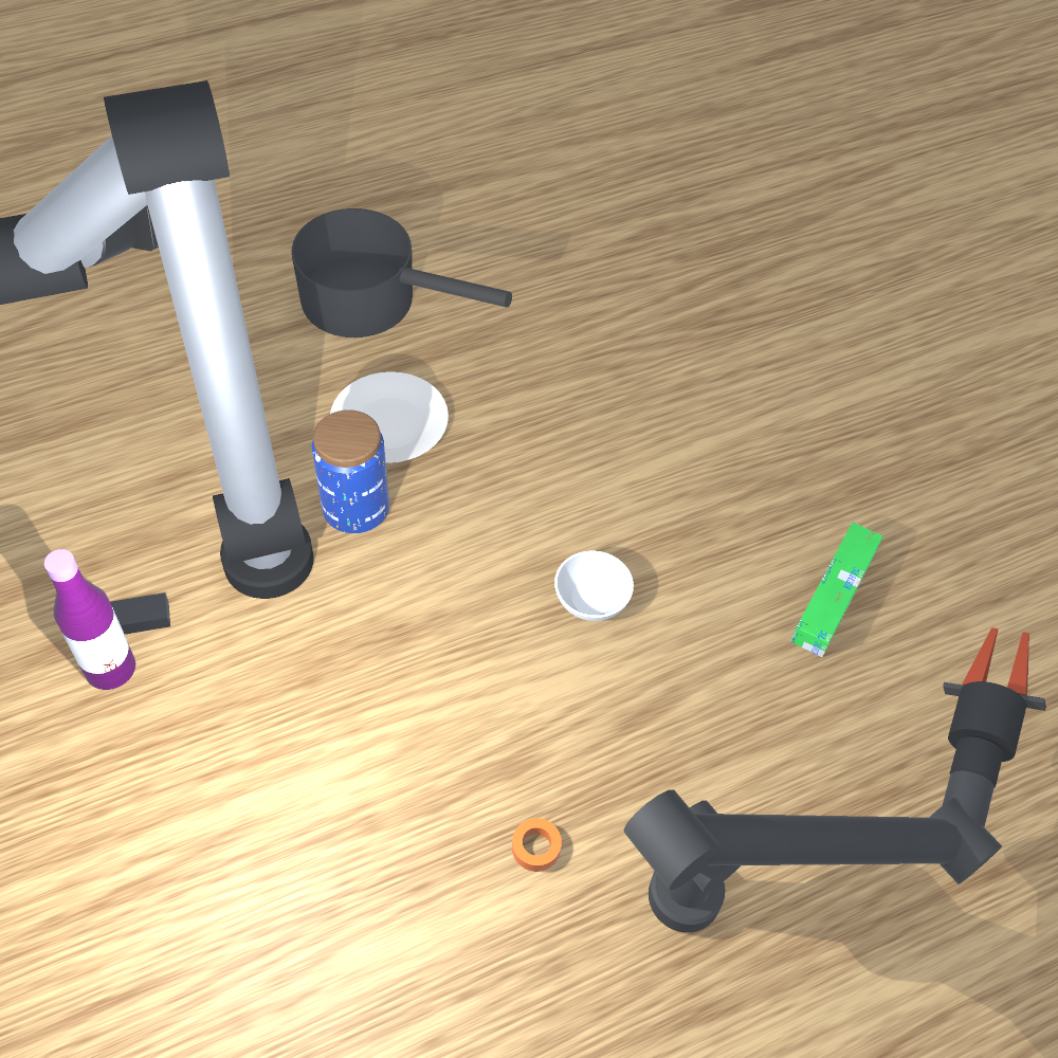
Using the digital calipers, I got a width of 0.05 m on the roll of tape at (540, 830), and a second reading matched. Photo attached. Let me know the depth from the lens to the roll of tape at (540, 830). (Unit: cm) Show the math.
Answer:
Actual span ~ 5.0 cm (from the question)
Opposite edges: (512, 844), (561, 844)
Apparent span = 561 - 512 = 49 px
Focal length ~ 1280 px
Depth = focal length * actual span / apparent span = 1280 * 5.0 / 49 = 130.6 cm
